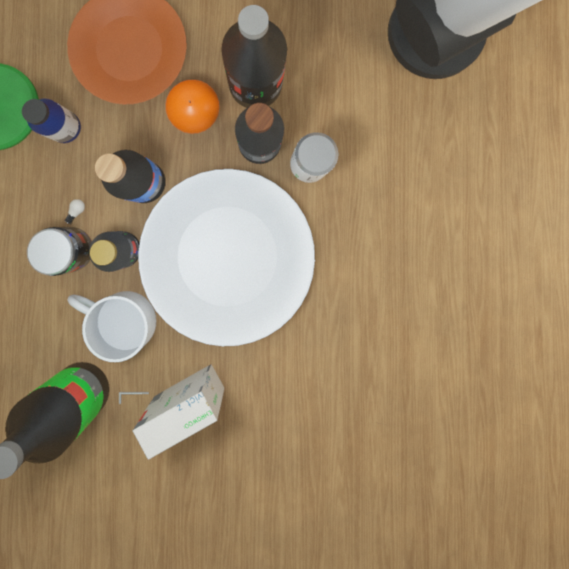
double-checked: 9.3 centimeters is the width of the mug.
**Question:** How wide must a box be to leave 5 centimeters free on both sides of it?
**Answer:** 19.3 centimeters.

